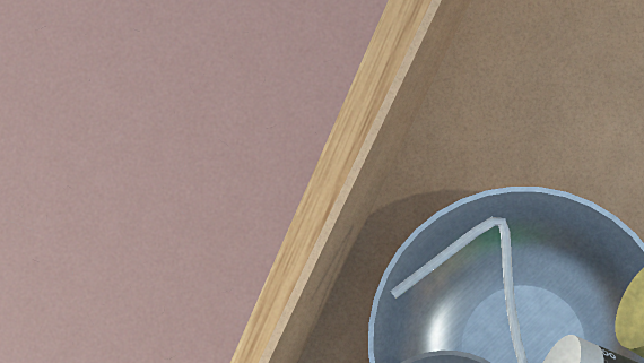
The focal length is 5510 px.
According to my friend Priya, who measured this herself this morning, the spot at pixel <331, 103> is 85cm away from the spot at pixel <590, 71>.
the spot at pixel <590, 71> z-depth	324cm
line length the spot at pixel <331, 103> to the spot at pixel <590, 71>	85cm
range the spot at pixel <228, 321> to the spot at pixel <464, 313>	85cm
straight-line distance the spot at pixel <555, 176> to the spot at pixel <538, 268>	6cm
